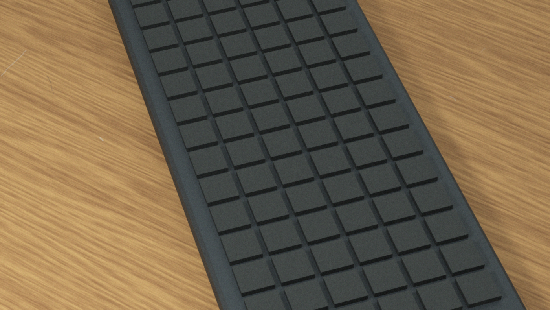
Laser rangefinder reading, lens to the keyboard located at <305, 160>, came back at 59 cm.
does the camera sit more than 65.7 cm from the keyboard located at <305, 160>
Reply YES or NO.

NO

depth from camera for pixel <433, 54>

approx. 65.5 cm

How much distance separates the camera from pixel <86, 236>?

approx. 58.2 cm

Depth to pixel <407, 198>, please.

approx. 57.8 cm

